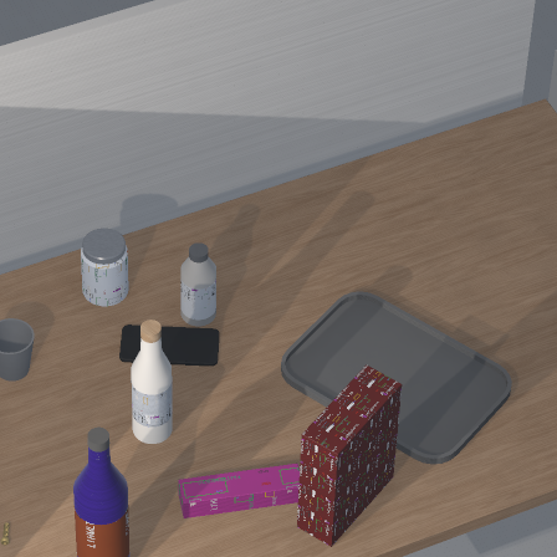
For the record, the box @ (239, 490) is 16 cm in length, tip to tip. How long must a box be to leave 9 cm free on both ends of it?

34 cm

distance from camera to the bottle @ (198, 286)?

about 372 cm

